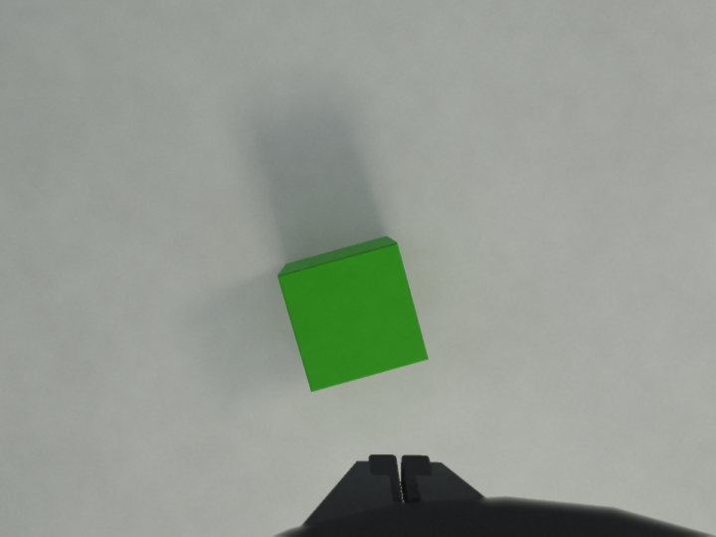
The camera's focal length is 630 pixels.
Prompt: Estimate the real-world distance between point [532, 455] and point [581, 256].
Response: ~9.2 cm

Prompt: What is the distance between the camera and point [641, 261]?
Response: ~27.5 cm

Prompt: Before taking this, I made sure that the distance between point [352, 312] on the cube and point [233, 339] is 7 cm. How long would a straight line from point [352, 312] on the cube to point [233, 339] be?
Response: 7 cm

